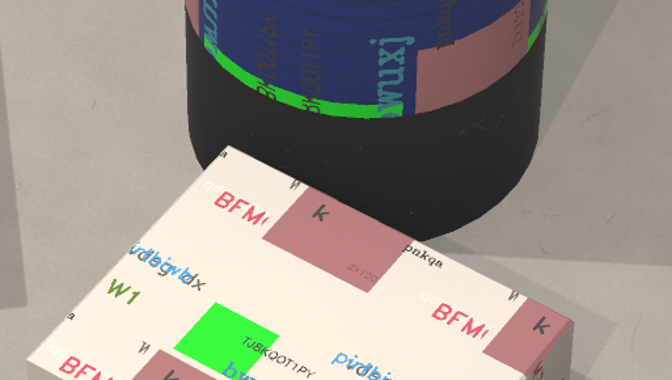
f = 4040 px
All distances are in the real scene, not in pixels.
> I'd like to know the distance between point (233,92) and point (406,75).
4 centimeters.
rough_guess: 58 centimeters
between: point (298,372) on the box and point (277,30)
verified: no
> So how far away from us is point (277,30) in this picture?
80.4 centimeters.
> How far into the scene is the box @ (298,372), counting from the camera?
78.6 centimeters.
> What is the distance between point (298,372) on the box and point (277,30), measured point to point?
7 centimeters.
